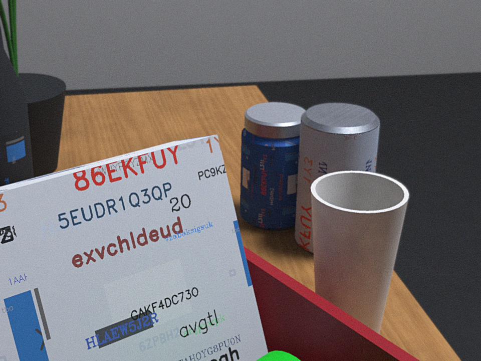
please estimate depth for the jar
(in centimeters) 76.6cm.
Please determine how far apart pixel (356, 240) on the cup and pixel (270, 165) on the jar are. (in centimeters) 18.8cm.
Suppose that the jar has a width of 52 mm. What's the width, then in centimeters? 5.2cm.
